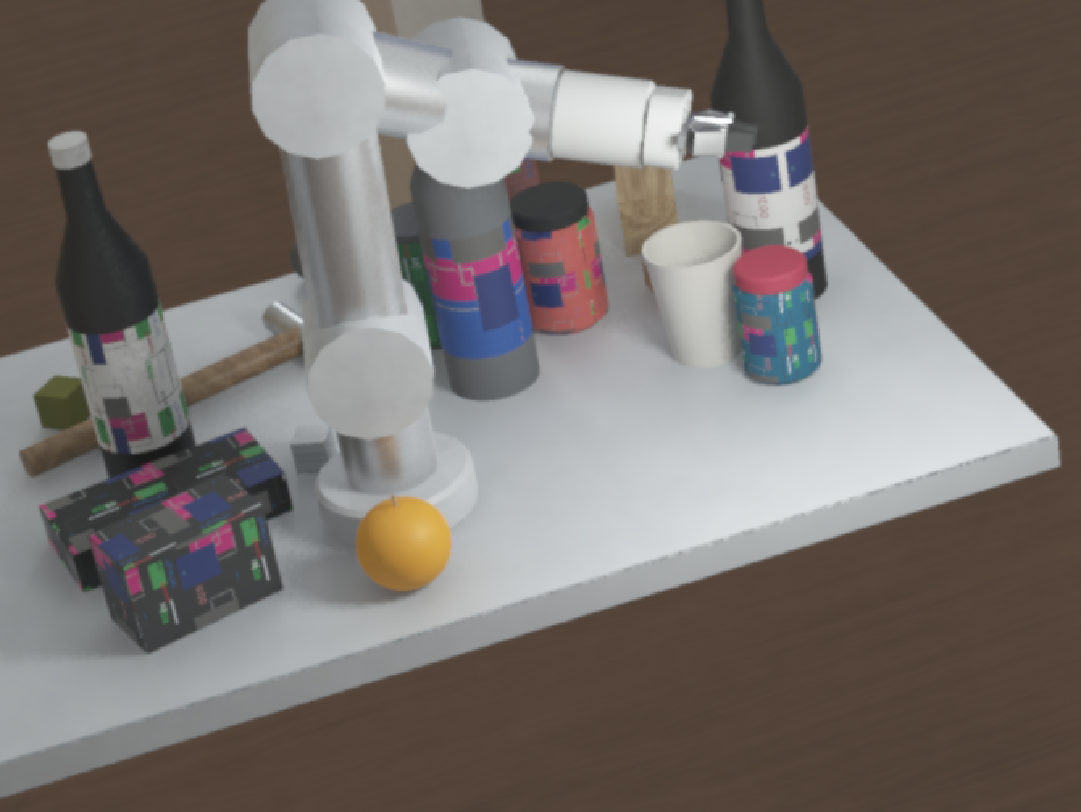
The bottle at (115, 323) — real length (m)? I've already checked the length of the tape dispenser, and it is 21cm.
0.28 m
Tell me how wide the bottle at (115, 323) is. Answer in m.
0.07 m
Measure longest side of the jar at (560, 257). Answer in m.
0.13 m
